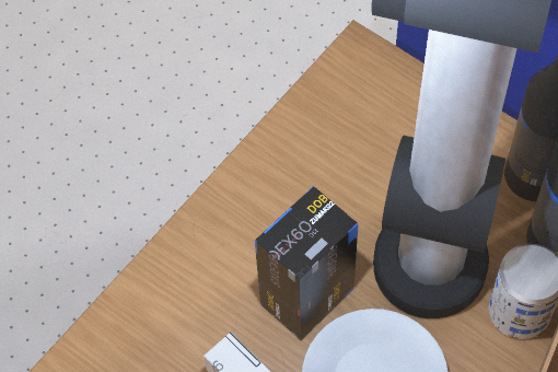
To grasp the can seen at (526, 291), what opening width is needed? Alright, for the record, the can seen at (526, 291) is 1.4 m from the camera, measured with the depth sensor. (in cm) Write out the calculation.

Distance = 140.0 cm (your figure)
Opposite edges: (496, 281), (557, 301)
Apparent span = √((557 - 496)² + (301 - 281)²) = 64 px
Focal length ≈ 1250 px
Real span = distance · apparent span / focal length = 140.0 · 64 / 1250 = 7.2 cm
